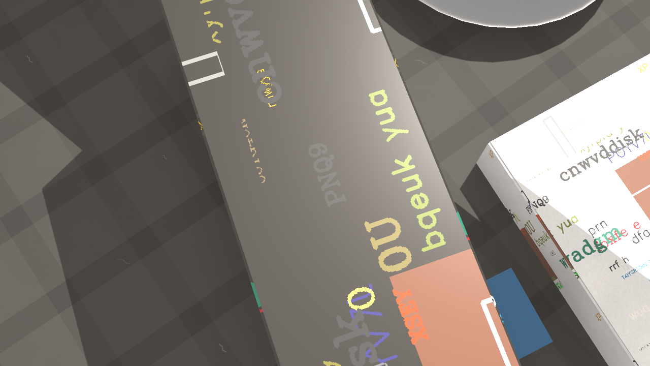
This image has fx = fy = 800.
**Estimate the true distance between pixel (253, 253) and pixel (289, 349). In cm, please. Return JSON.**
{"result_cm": 2.9}

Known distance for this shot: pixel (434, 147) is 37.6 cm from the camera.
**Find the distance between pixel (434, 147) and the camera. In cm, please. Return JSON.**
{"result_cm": 37.6}

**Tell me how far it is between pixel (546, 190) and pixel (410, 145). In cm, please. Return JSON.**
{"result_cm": 13.9}

